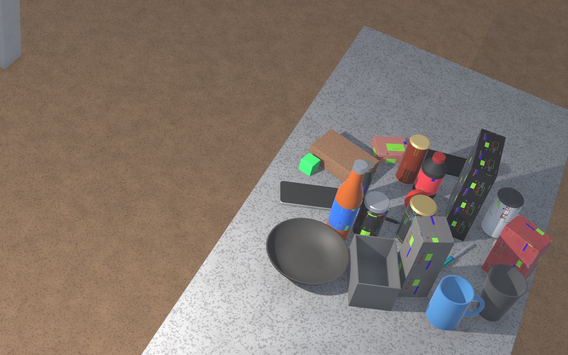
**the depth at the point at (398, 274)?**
The point at (398, 274) sits about 1.91 meters away.

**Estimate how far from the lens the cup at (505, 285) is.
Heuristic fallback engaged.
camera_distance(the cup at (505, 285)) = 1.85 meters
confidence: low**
That's 1.98 meters.

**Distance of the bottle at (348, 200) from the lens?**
Roughly 1.96 meters from the viewpoint.

